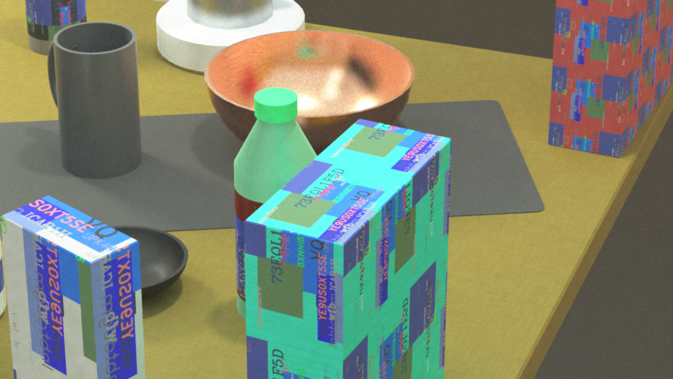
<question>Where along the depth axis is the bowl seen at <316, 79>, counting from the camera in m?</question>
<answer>1.76 metres.</answer>
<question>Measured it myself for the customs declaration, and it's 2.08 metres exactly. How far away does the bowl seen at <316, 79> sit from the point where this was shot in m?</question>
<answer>2.08 metres.</answer>
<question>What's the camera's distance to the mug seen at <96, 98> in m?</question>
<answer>1.92 metres.</answer>
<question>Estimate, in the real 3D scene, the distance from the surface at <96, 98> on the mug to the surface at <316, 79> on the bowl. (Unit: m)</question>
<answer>0.26 metres.</answer>
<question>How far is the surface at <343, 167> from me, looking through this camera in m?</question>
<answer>1.48 metres.</answer>
